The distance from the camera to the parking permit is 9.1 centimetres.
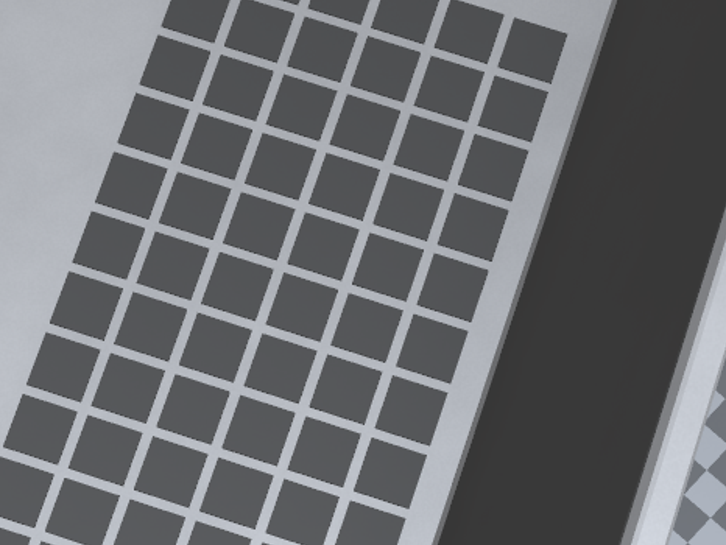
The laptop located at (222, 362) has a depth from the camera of 96.2 centimetres.
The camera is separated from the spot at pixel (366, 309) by 96.9 centimetres.
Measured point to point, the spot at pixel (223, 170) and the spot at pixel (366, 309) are 5.7 centimetres apart.
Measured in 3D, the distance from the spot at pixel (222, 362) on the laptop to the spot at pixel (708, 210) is 19.8 centimetres.
